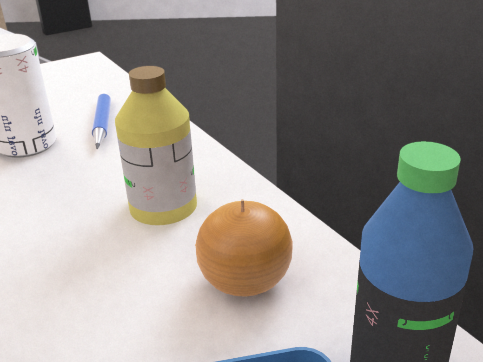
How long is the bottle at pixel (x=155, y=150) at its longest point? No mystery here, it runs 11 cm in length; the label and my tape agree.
11 cm

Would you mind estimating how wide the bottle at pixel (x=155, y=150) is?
about 4.8 cm

